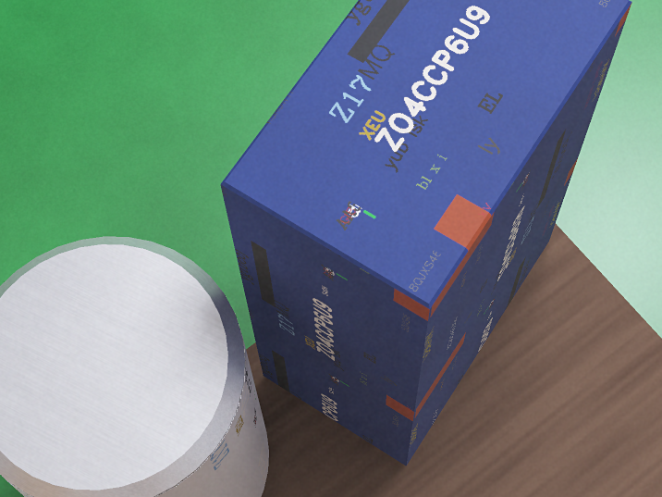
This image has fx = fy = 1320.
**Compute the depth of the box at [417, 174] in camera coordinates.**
Approx. 0.309 m.

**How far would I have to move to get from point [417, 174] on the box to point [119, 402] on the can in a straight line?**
Approx. 0.097 m.

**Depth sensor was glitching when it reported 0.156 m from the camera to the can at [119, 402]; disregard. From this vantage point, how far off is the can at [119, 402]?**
Approx. 0.337 m.

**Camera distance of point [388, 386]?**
Approx. 0.37 m.

